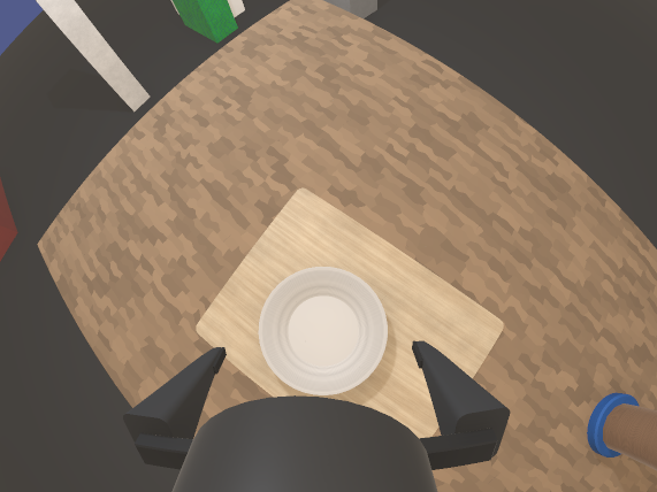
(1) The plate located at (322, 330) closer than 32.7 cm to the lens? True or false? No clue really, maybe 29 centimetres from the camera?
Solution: false
